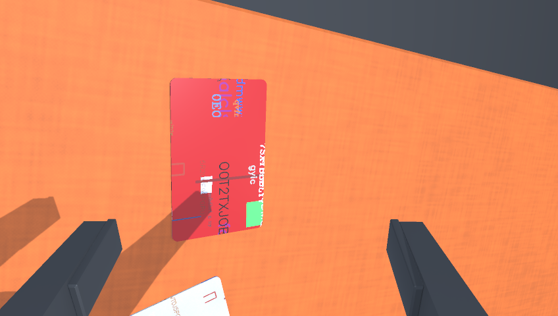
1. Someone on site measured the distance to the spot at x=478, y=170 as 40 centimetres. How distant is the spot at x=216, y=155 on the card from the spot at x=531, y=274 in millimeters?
405
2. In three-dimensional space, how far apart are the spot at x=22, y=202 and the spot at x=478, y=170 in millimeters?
357
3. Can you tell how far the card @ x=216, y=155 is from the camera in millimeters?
266
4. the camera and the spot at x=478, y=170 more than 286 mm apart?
Yes.
